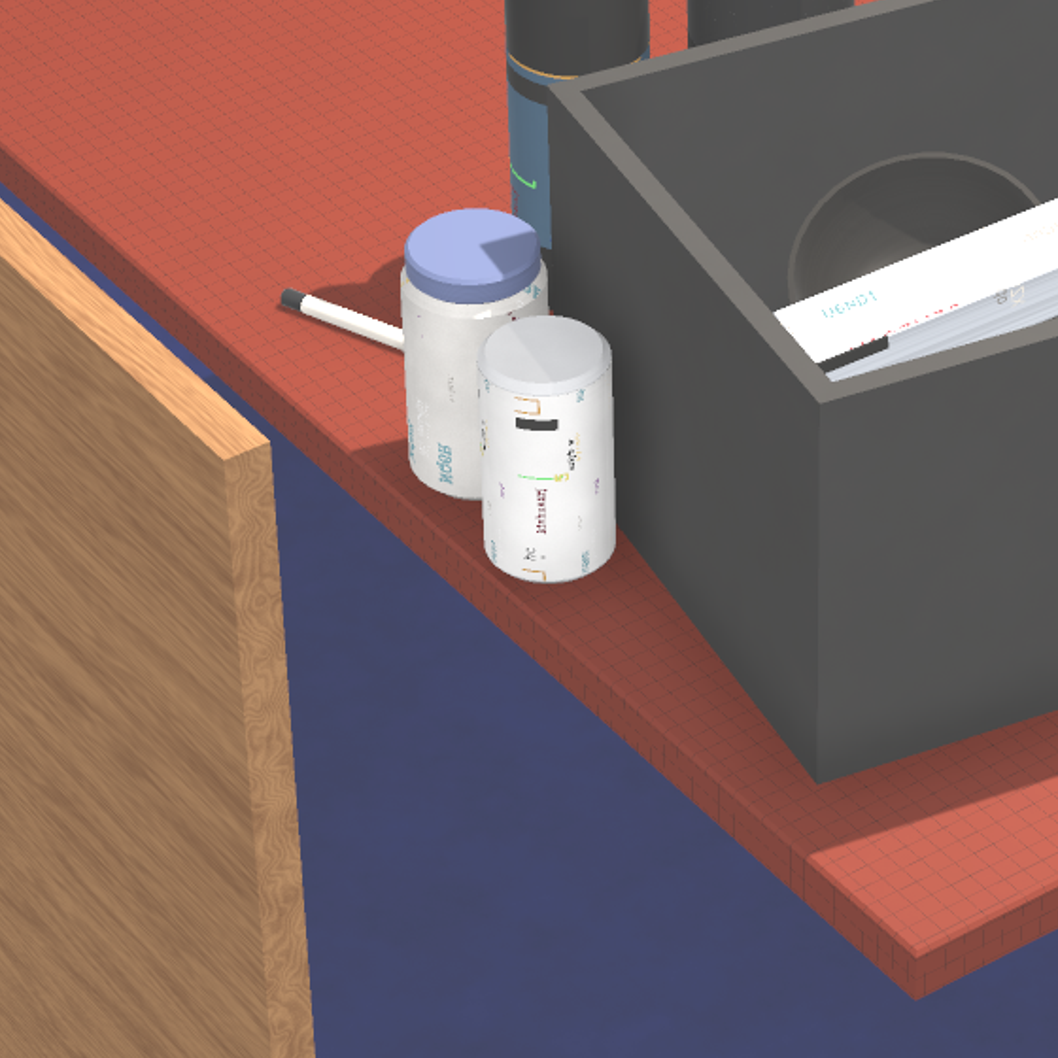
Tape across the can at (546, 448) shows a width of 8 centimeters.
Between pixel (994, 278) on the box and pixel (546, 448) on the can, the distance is 29 centimeters.
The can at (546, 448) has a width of 8 centimeters.
